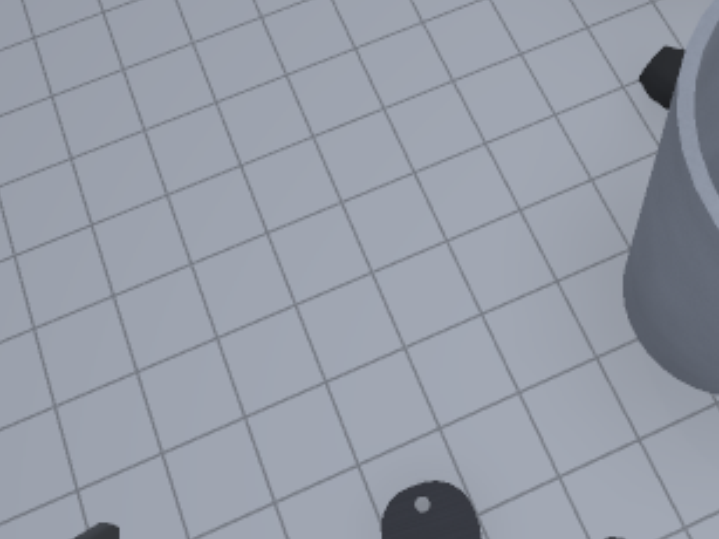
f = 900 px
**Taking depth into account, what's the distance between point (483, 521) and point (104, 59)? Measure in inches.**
7.2 inches or so.

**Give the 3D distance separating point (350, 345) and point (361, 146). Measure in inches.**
That's roughly 2.4 inches.

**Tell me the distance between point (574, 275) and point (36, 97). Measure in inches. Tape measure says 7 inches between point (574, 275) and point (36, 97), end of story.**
I get 7 inches.

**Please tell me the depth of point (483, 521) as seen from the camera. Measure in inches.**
The depth is 9.5 inches.

